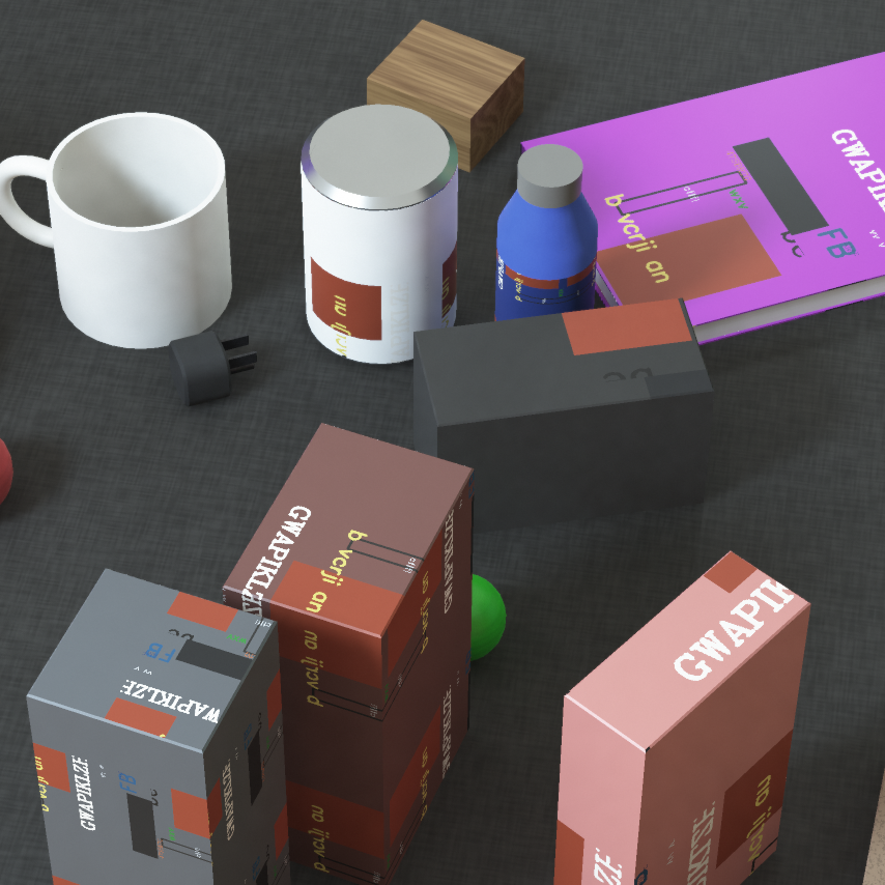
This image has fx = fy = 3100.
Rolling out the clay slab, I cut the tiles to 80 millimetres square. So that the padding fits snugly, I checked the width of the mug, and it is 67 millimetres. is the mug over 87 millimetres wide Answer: No.
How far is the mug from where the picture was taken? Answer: 1070 millimetres.
